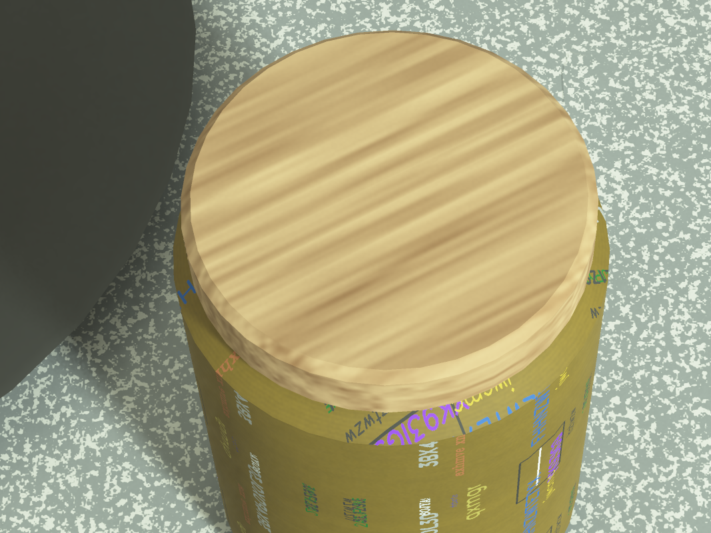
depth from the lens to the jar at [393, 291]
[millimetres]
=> 374
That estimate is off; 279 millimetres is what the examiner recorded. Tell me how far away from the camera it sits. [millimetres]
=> 279
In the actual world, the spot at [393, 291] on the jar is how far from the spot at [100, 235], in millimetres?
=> 115
